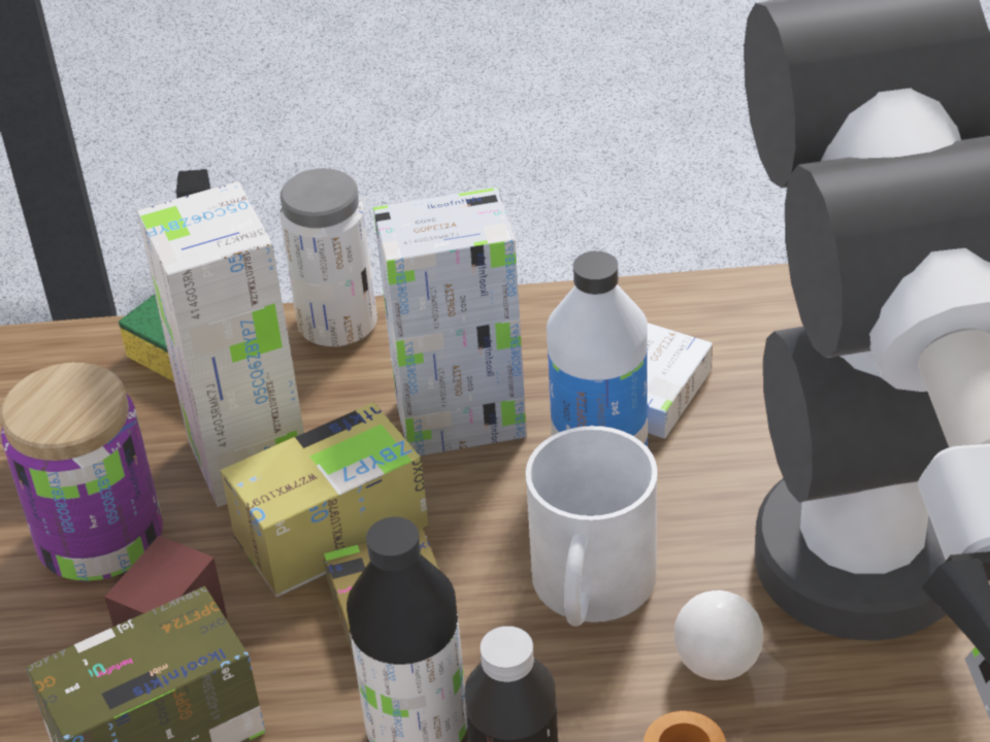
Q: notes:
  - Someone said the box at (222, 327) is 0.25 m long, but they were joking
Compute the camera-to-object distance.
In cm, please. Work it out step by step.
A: Physical span ≈ 19.1 cm
Opposite edges: (197, 194), (255, 453)
Span in the image = √((255 - 197)² + (453 - 194)²) = 265 px
Focal length ≈ 1930 px
Distance from the camera = focal length × physical span / span in the image = 1930 × 19.1 / 265 = 139.1 cm
